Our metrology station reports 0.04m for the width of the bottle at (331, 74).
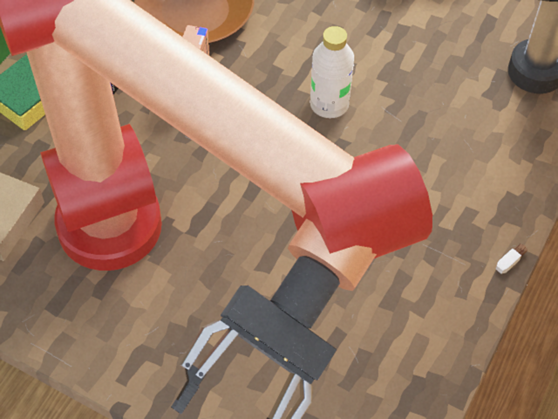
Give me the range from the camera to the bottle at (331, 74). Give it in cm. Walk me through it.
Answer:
Physical span ≈ 4.0 cm (your figure)
Edges: (312, 70), (351, 73)
Span in pixels = √((351 - 312)² + (73 - 70)²) = 39 px
Focal length ≈ 1020 px
Distance from the camera = focal length × physical span / span in pixels = 1020 × 4.0 / 39 = 104.6 cm
